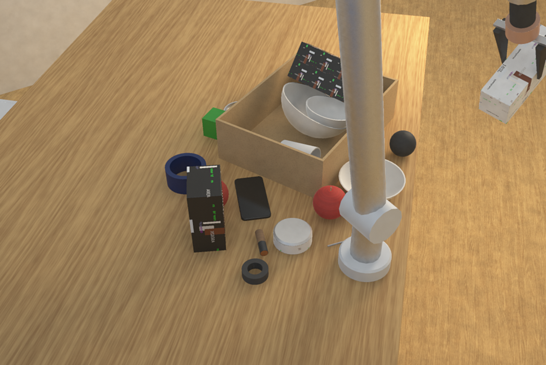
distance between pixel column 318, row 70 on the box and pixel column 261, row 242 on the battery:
52 cm
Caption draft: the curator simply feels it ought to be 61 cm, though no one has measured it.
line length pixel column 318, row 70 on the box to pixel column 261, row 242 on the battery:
52 cm
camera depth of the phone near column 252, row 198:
150 cm
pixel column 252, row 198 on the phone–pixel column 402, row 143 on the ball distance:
40 cm
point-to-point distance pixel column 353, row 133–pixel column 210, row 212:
38 cm
